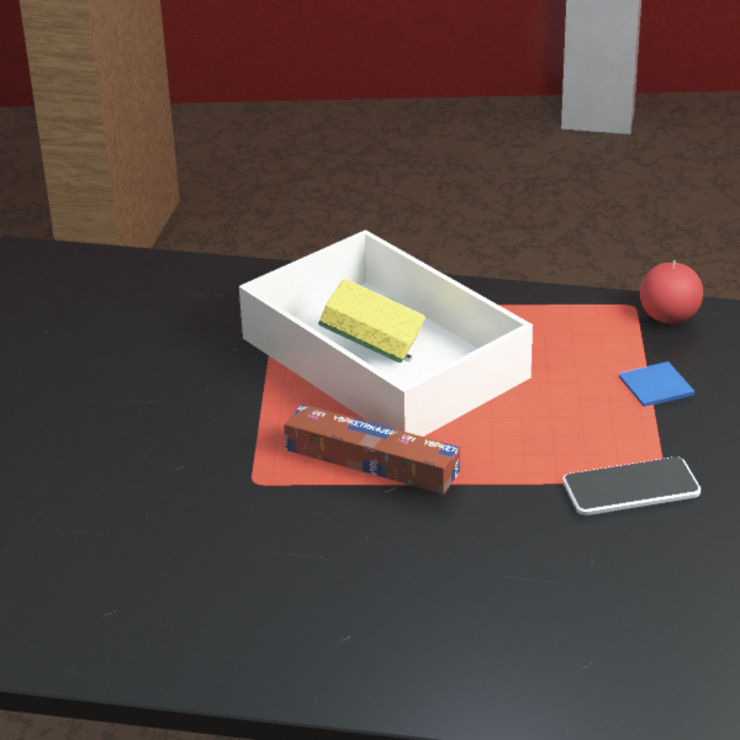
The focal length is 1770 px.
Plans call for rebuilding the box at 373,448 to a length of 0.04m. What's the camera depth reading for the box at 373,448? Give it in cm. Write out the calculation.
Physical span ≈ 20.1 cm
Edges: (285, 424), (457, 472)
Span in pixels = √((457 - 285)² + (472 - 424)²) = 179 px
Depth = focal length × physical span / span in pixels = 1770 × 20.1 / 179 = 198.8 cm
